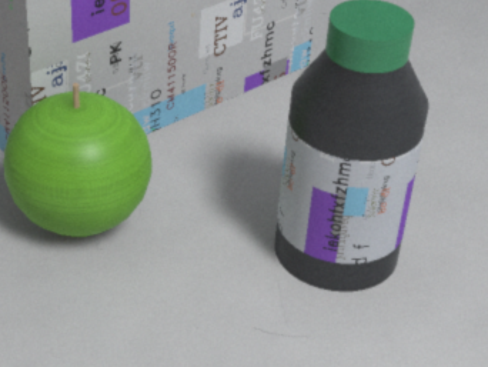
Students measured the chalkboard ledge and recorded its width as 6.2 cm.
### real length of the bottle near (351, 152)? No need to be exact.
around 11 cm

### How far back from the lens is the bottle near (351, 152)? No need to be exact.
It's about 41 cm away.

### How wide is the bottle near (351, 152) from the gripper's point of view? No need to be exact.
5 cm or so.

